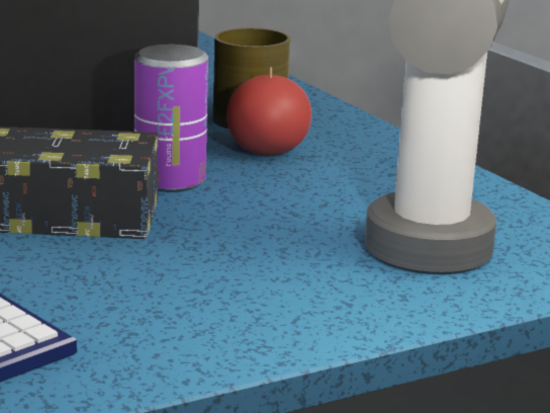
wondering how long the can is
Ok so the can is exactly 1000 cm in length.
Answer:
Roughly 13.1 cm. The 1000 cm figure must have the wrong number or unit.
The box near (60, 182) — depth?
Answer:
around 107.7 cm
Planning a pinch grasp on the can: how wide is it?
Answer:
around 6.4 cm
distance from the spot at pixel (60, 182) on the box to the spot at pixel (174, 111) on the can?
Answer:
around 14 cm
